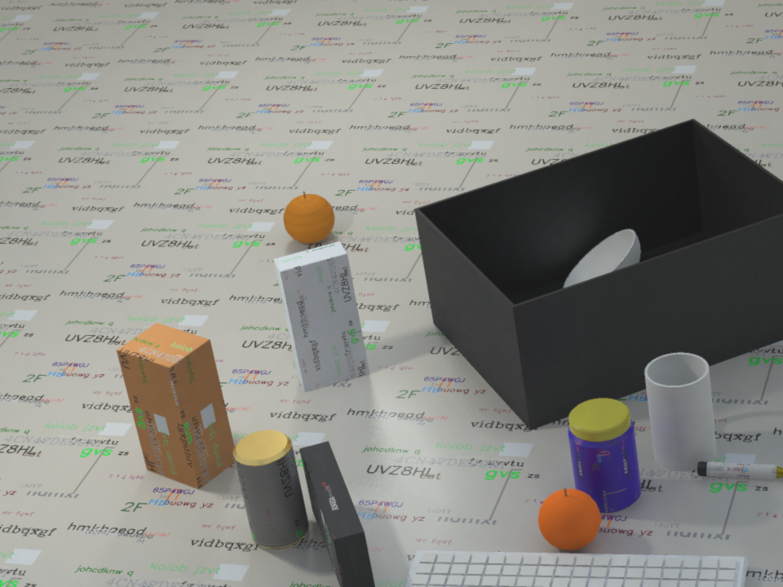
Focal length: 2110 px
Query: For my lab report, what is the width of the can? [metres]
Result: 0.06 metres.
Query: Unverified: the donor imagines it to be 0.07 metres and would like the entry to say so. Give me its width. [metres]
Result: 0.06 metres.
